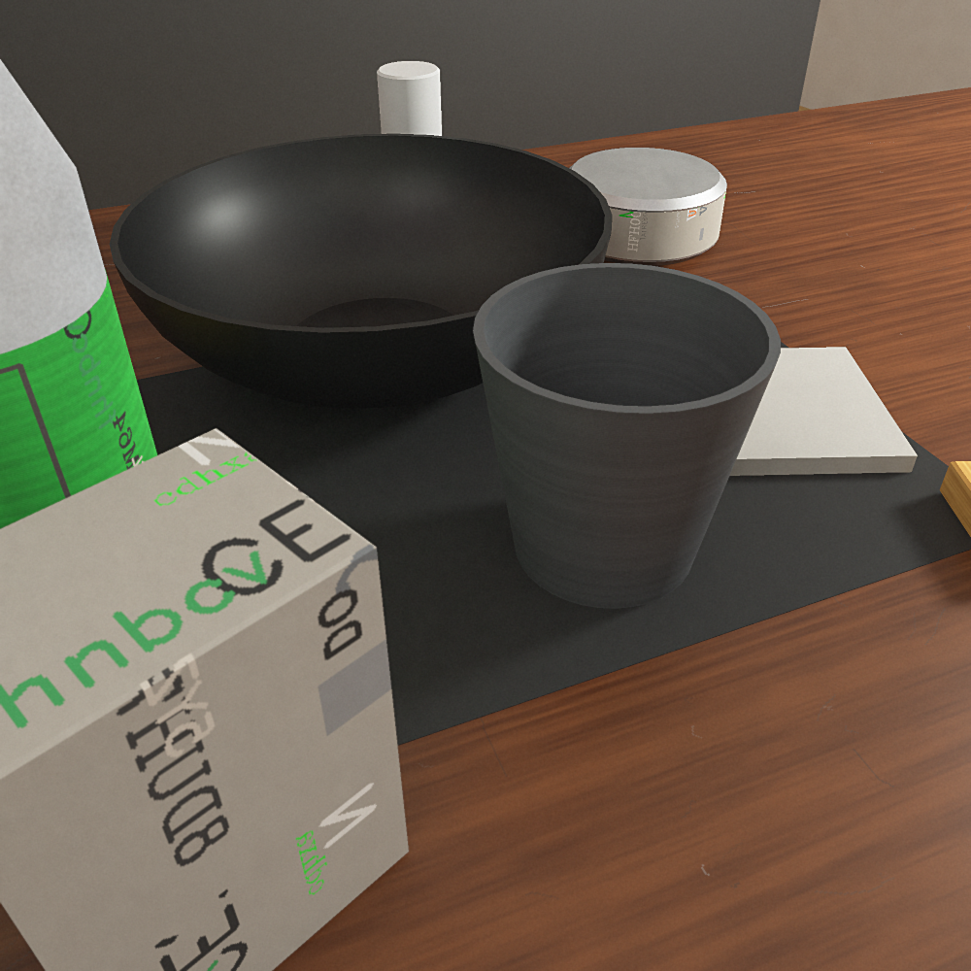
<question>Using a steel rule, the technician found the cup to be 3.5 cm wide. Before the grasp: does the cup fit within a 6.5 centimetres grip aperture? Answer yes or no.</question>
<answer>yes</answer>
